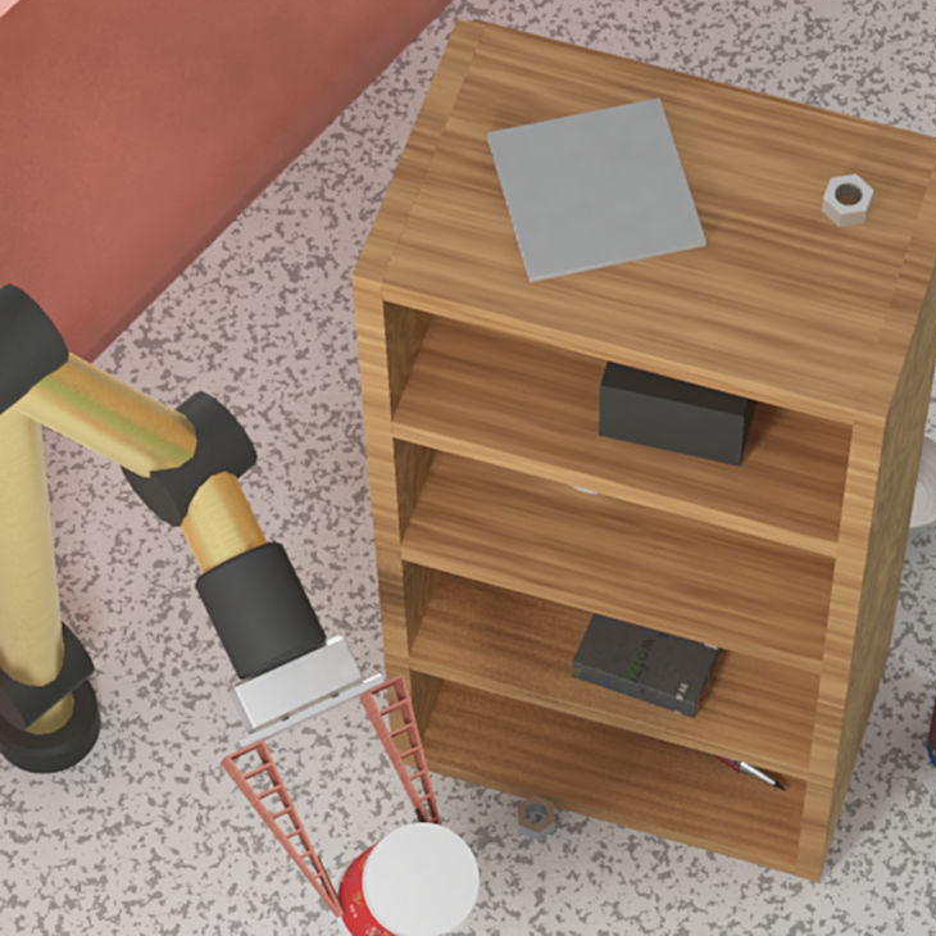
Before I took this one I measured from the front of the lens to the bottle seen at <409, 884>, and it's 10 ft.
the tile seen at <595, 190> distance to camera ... 10 ft
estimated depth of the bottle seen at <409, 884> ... 10 ft
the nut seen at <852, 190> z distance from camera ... 10 ft
